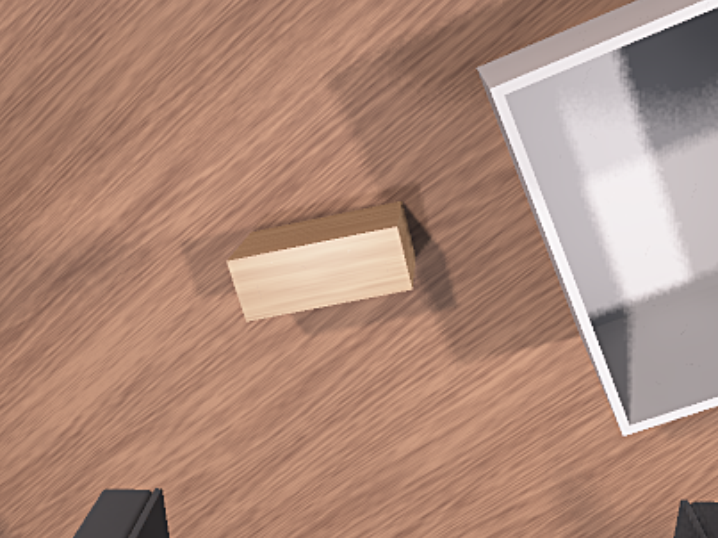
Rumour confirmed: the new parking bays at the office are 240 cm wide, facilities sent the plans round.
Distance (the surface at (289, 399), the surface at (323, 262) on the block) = 10.1 cm
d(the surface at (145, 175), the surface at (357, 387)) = 14.4 cm
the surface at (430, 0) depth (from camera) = 26.3 cm
